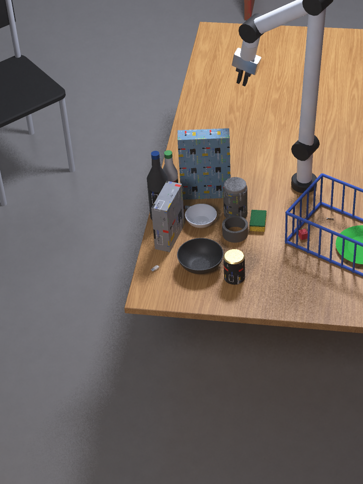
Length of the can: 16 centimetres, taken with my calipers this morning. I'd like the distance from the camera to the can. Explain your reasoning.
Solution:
Actual size ≈ 16.0 cm (from the question)
Edge pixels: (234, 249), (234, 284)
Size in pixels = 284 - 249 = 35 px
Focal length ≈ 1110 px
Distance from the camera = focal length * actual size / size in pixels = 1110 * 16.0 / 35 = 507.4 cm
